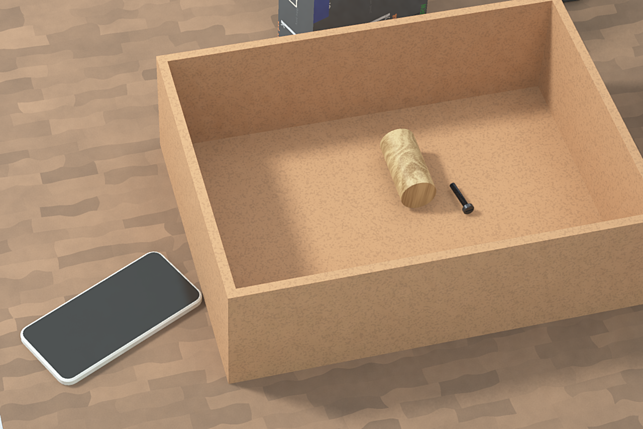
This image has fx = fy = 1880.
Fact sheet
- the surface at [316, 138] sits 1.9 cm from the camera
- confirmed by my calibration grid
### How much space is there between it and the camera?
That 1.9 cm doesn't fit this picture. I'd estimate 1.86 meters.

